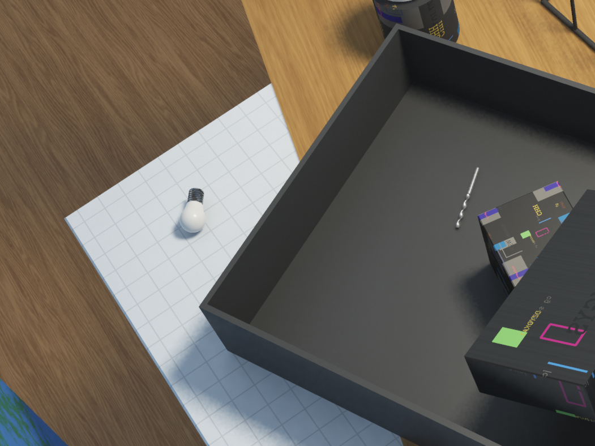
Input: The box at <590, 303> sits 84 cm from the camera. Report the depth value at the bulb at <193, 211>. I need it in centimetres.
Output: 107.3 centimetres
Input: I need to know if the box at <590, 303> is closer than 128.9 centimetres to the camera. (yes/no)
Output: yes
